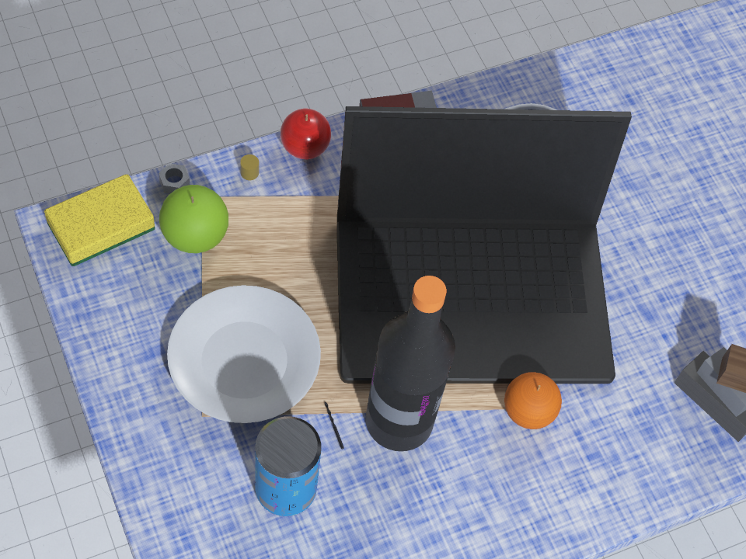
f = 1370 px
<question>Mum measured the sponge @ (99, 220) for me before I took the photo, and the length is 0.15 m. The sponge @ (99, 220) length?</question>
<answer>0.15 m</answer>
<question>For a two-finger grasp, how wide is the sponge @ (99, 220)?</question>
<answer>0.1 m</answer>
